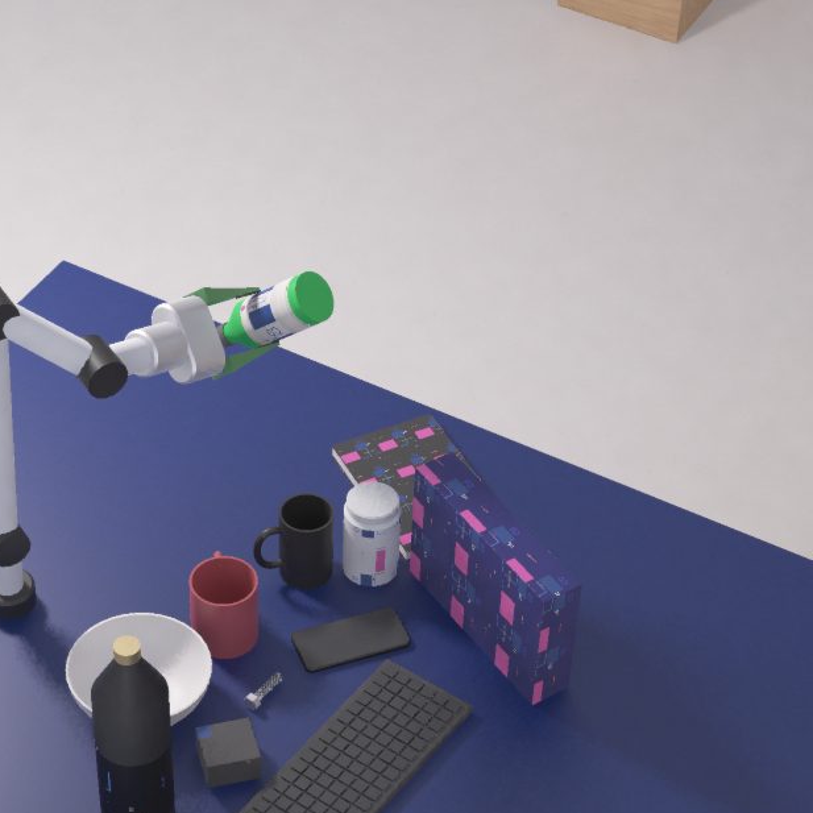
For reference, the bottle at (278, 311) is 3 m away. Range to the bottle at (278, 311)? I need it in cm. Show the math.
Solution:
Distance from the camera ≈ 300.0 cm (from the question)
No estimate is needed, so the answer is 300.0 cm.
